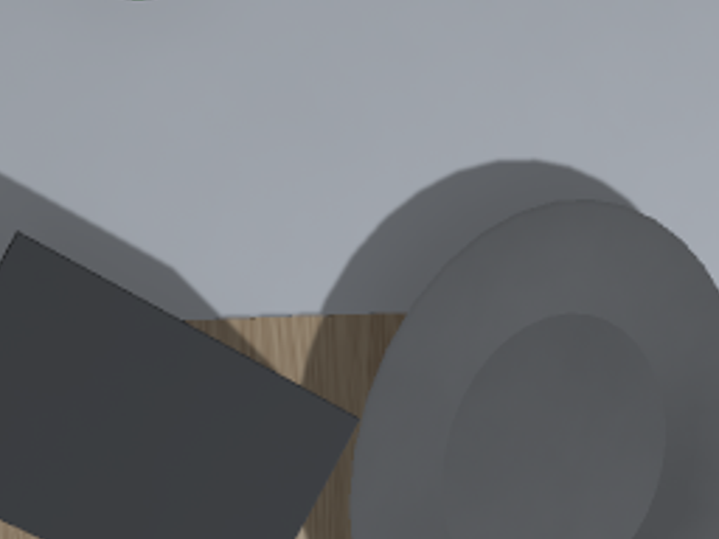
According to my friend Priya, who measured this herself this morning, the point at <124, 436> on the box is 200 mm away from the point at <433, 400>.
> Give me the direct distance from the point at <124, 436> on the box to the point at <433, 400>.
200 mm.
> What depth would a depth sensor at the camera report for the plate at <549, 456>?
Roughly 494 mm.
